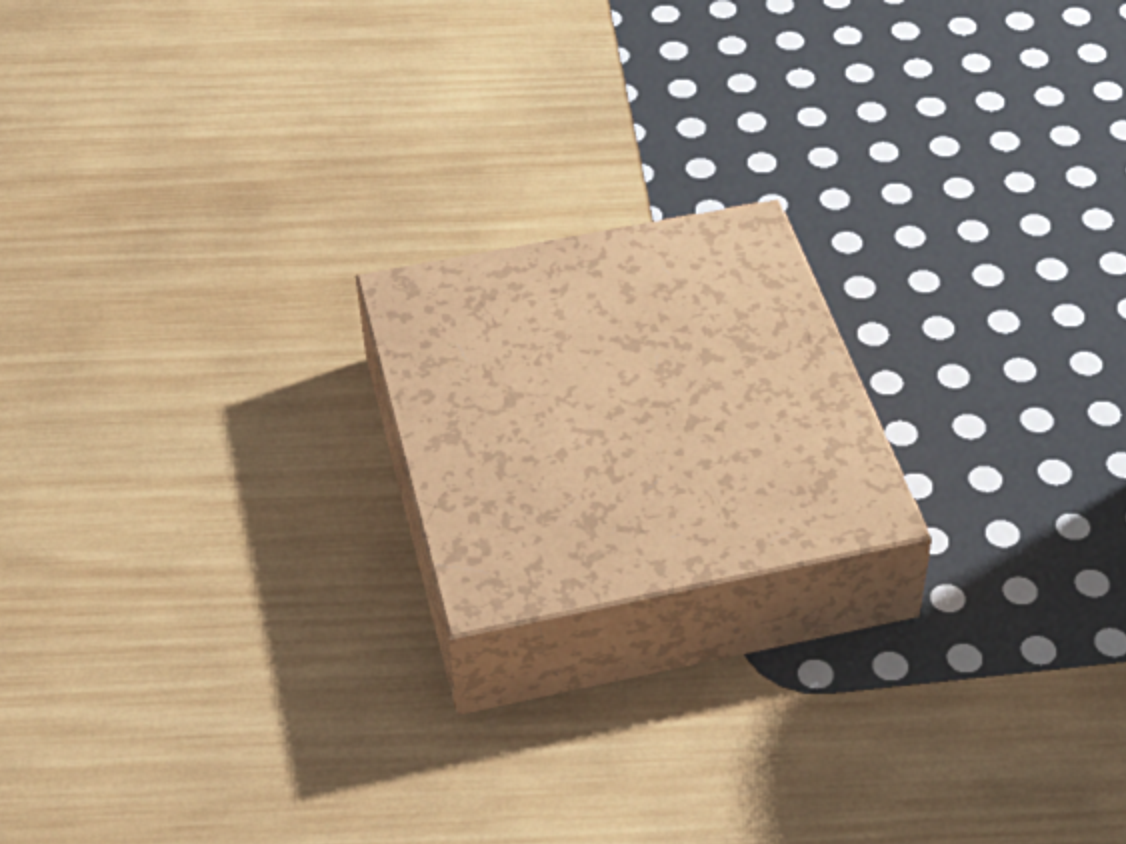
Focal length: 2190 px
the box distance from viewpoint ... 50.5 cm
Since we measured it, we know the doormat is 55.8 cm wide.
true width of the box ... 11.2 cm
